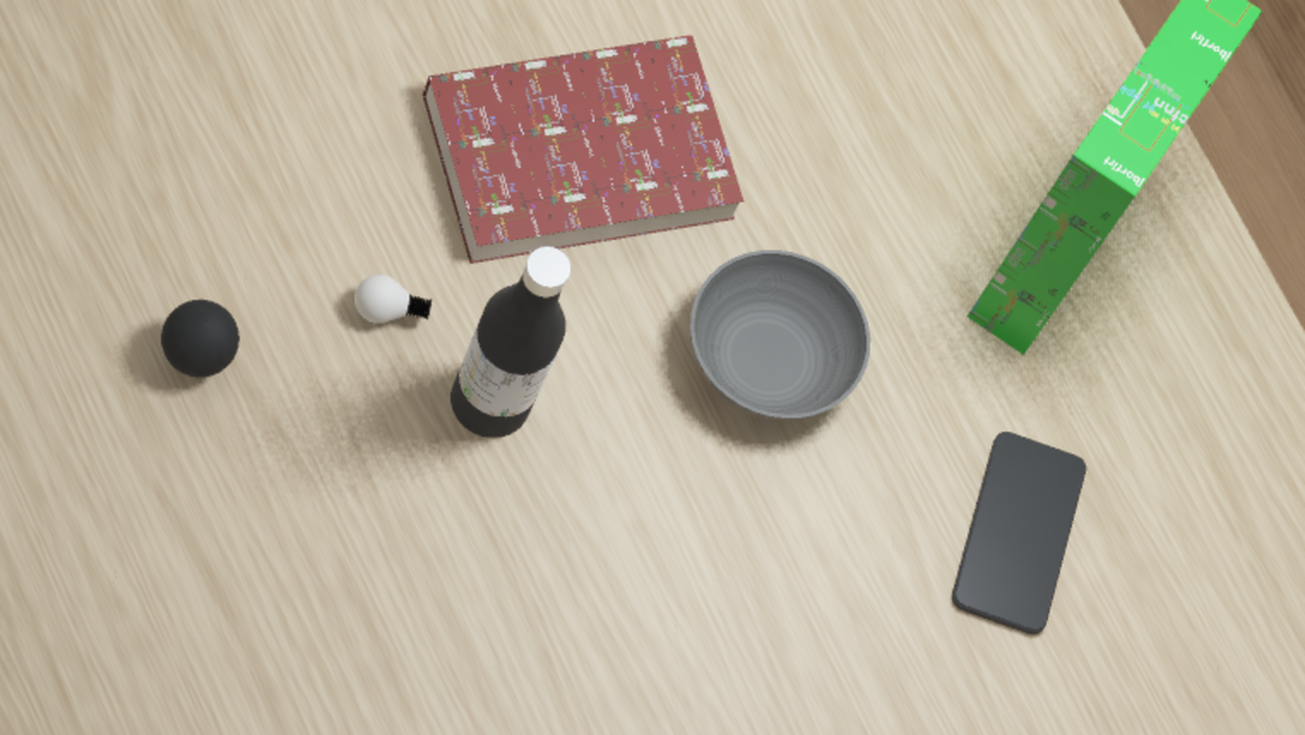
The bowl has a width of 0.13 meters.
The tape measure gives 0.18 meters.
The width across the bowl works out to 0.18 meters.
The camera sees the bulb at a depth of 4.24 meters.
